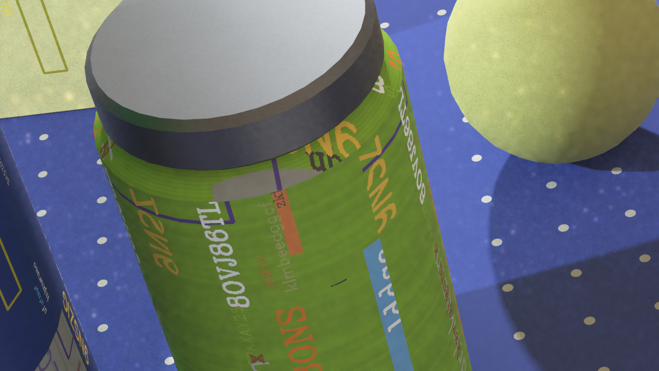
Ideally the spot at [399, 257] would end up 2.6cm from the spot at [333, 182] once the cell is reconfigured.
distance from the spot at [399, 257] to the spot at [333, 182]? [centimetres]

approx. 3.5cm

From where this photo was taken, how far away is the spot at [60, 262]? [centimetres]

approx. 62.7cm

